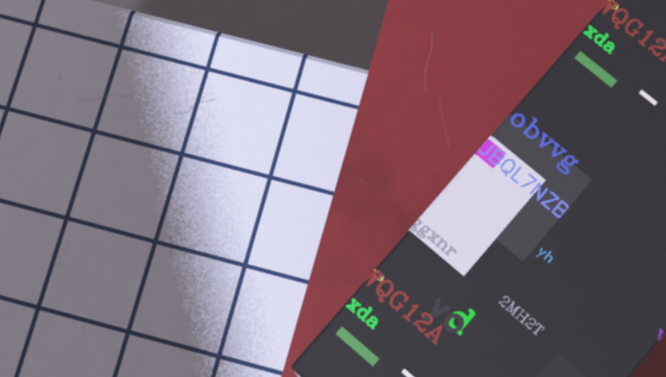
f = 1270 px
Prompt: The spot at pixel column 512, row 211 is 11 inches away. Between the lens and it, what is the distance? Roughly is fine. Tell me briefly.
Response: It's 11 inches away.

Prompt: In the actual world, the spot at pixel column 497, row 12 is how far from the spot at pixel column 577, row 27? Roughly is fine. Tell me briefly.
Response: 1 inch

